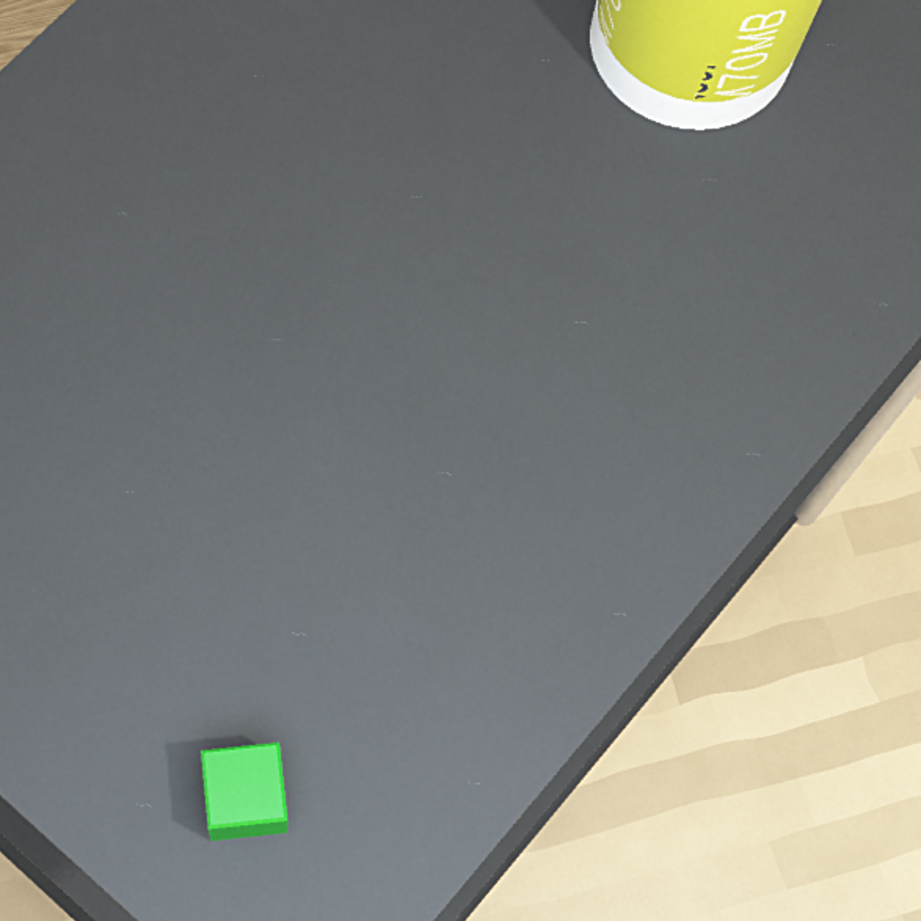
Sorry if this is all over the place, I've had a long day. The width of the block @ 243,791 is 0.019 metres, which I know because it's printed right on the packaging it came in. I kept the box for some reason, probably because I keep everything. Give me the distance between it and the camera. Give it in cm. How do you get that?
Real size = 1.9 cm (given)
Edge pixels: (206, 795), (282, 787)
Size in pixels = √((282 - 206)² + (795 - 787)²) = 76 px
Focal length ≈ 1910 px
Depth = focal length × real size / size in pixels = 1910 × 1.9 / 76 = 47.8 cm
